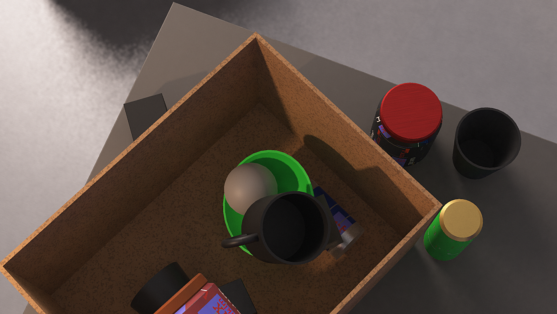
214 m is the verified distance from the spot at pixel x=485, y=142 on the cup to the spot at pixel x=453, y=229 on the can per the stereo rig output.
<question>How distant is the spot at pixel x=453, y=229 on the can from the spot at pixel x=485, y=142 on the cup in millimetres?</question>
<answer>That 214 m doesn't fit this picture. I'd estimate 214 mm.</answer>
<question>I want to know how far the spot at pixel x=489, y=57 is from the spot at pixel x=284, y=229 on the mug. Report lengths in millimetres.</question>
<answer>1356 mm</answer>
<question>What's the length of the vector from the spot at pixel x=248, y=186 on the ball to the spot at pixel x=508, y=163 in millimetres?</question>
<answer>336 mm</answer>
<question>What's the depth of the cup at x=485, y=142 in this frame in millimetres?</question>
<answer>1251 mm</answer>
